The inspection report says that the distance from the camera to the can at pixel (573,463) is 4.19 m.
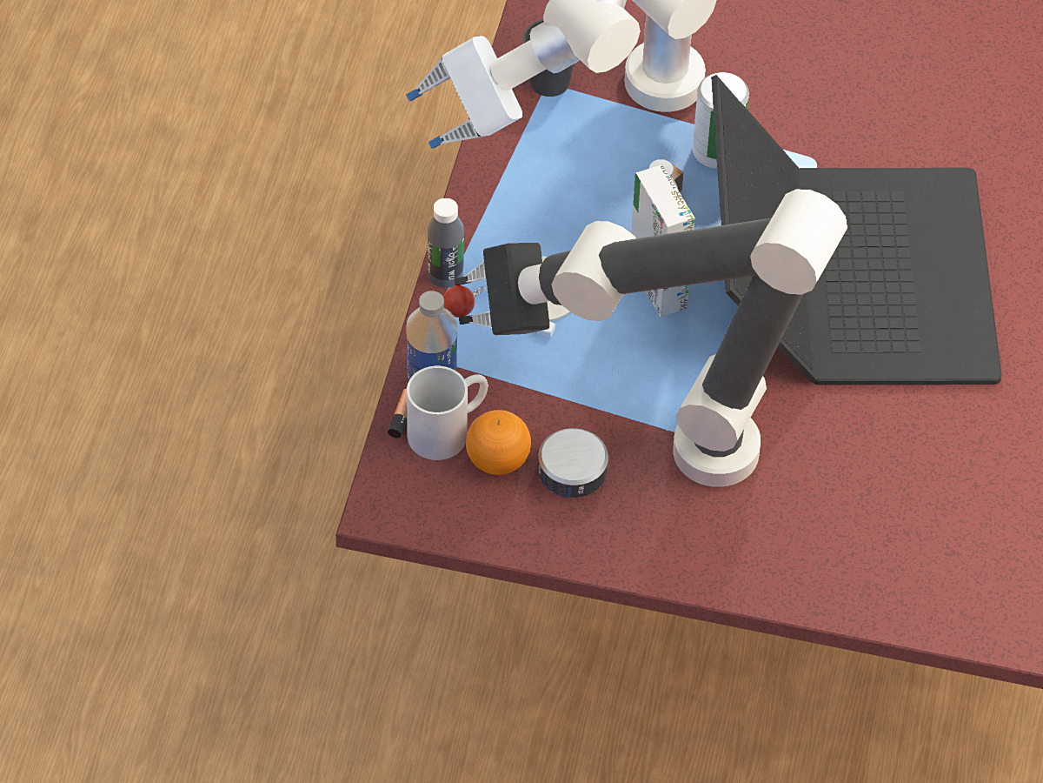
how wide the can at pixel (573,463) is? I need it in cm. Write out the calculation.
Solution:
Depth = 419.0 cm (as stated)
Edge pixels: (538, 462), (607, 462)
Span in pixels = 607 - 538 = 69 px
Focal length ≈ 3460 px
True span = depth × span in pixels / focal length = 419.0 × 69 / 3460 = 8.4 cm
